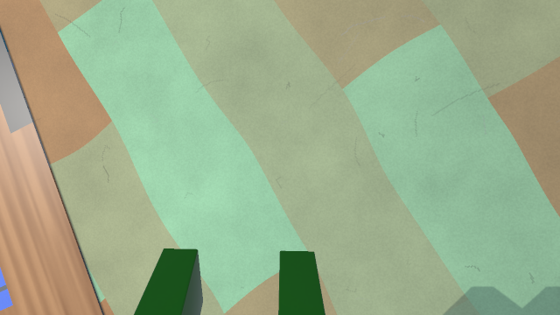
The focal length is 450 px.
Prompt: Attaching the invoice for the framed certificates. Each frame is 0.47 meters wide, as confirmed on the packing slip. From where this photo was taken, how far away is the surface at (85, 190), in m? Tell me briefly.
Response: The camera is 0.203 meters from the surface at (85, 190).

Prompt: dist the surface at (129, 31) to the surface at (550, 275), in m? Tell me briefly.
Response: My estimate is 0.2 meters.

